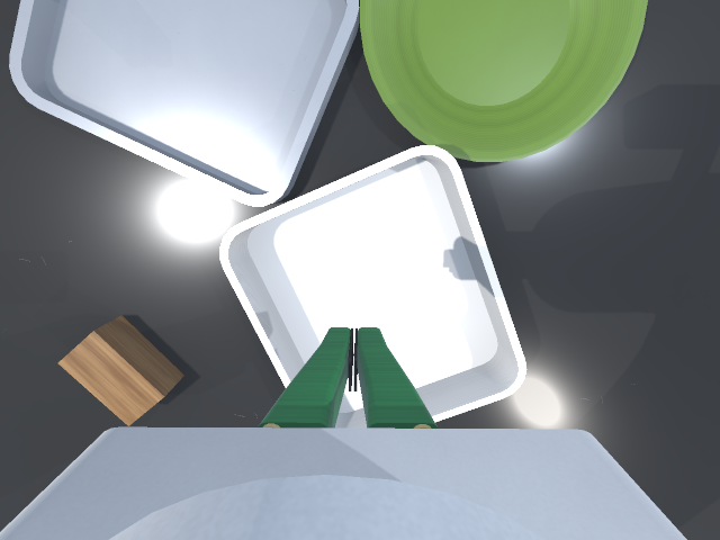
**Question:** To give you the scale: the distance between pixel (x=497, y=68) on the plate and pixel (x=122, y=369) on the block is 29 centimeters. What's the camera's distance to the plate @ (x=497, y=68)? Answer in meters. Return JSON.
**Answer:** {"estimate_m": 0.202}

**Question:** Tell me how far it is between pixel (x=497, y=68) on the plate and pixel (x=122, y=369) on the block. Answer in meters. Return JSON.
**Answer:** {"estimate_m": 0.29}

